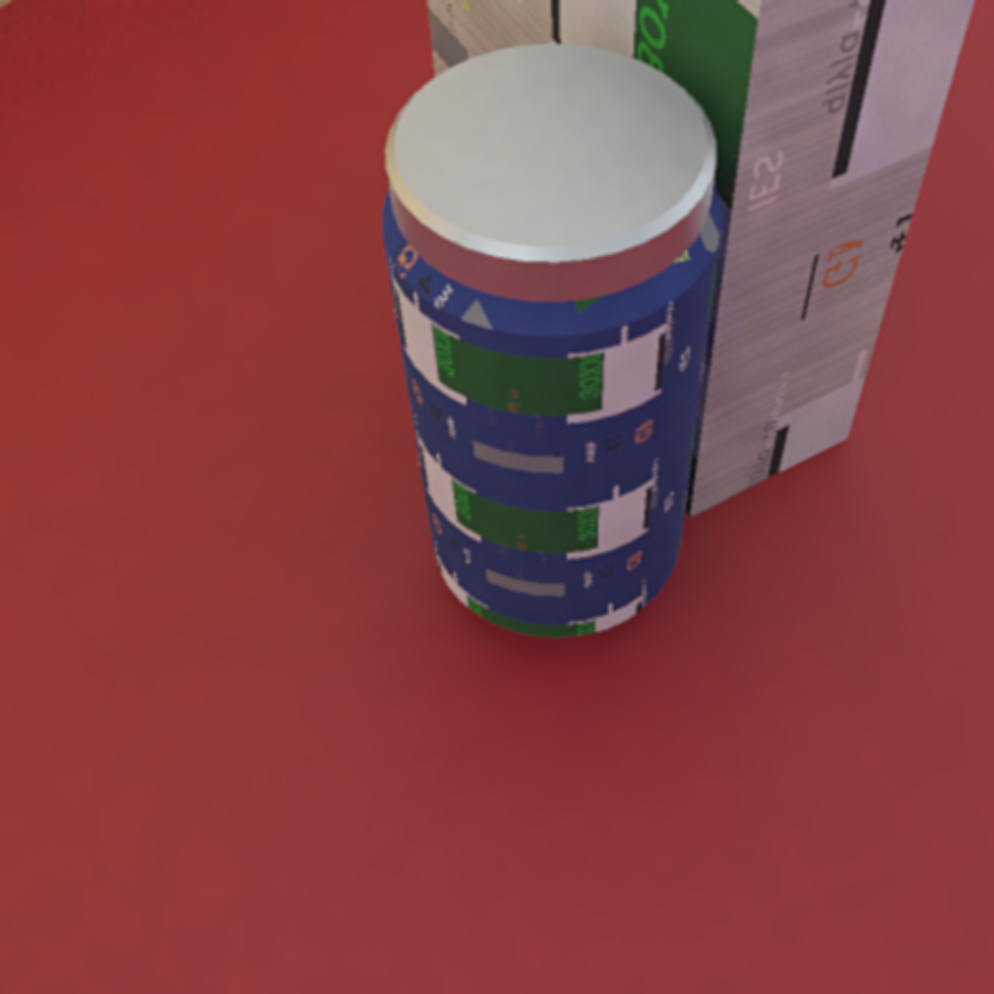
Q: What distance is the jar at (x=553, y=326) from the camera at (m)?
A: 0.256 m
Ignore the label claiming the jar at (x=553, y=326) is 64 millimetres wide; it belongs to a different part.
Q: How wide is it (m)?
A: 0.07 m
